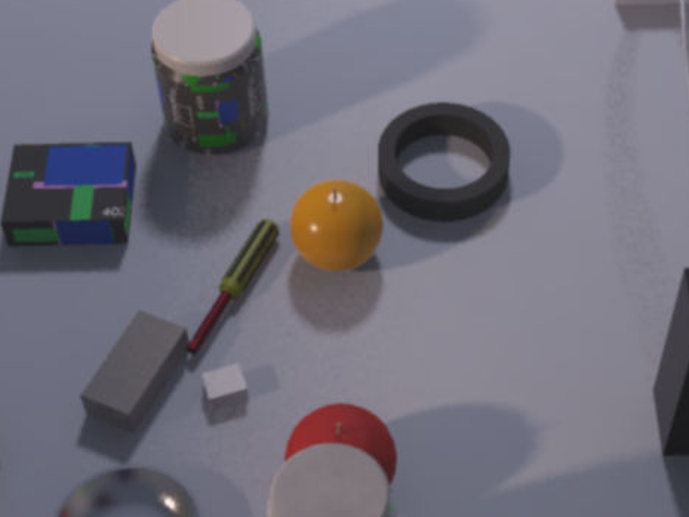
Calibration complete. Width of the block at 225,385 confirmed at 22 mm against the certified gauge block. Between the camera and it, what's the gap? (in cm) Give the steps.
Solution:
True span = 2.2 cm (as stated)
Edge pixels: (206, 392), (243, 381)
Span in pixels = √((243 − 206)² + (392 − 381)²) = 39 px
Focal length ≈ 1470 px
Depth = focal length × true span / span in pixels = 1470 × 2.2 / 39 = 82.9 cm
